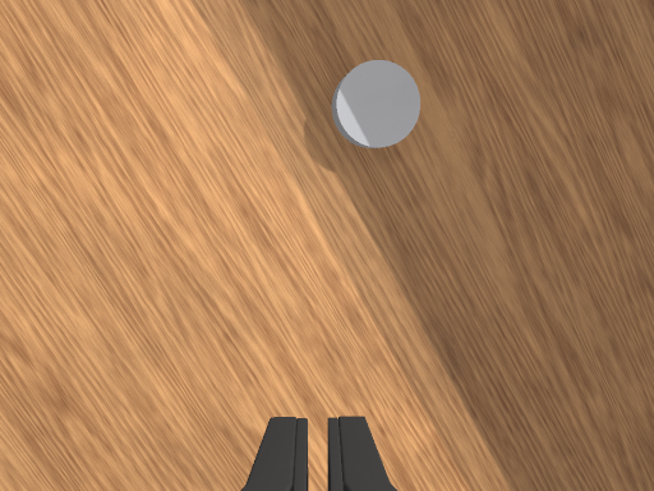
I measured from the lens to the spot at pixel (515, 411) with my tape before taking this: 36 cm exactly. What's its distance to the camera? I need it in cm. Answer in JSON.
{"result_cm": 36}
